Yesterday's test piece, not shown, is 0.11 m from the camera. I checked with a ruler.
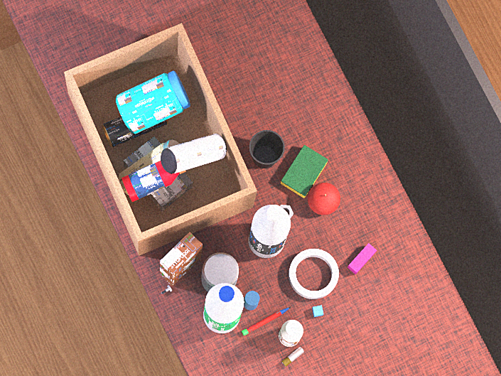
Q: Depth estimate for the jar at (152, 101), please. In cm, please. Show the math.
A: True span ≈ 13.9 cm
Edge pixels: (121, 116), (183, 87)
Apparent span = sqrt((183 - 121)^2 + (116 - 87)^2) = 68 px
Focal length ≈ 1920 px
Depth = focal length * true span / apparent span = 1920 * 13.9 / 68 = 392.5 cm
